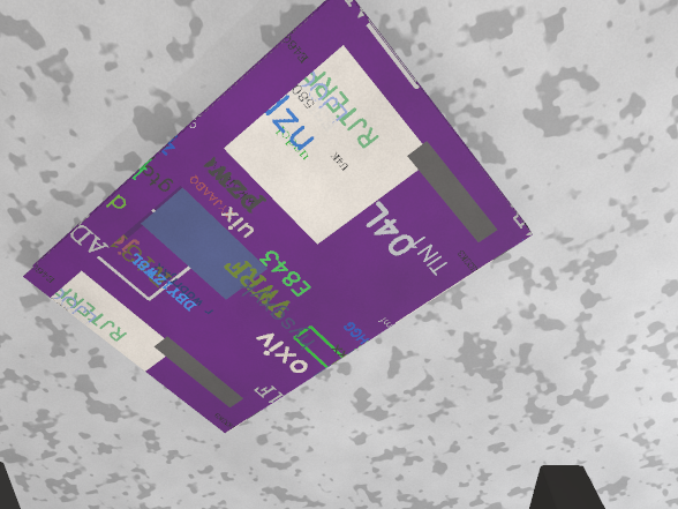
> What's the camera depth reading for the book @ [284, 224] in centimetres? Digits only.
23.2
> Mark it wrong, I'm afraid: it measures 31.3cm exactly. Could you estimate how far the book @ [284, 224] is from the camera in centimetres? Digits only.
31.3
